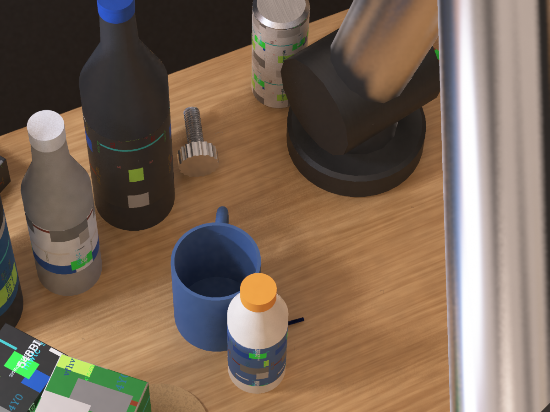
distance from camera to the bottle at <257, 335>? 1.42 m.
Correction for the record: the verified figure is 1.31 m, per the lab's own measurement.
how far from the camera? 1.31 m.
